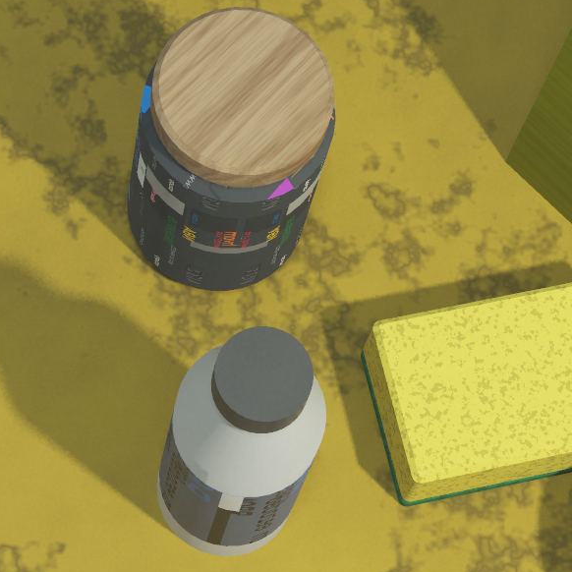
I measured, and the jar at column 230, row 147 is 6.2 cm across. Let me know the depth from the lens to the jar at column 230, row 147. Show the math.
Physical span = 6.2 cm (given)
Edge pixels: (138, 119), (318, 177)
Apparent span = sqrt((318 - 138)^2 + (177 - 119)^2) = 189 px
Focal length: about 2660 px
Distance = focal length * physical span / apparent span = 2660 * 6.2 / 189 = 87.3 cm
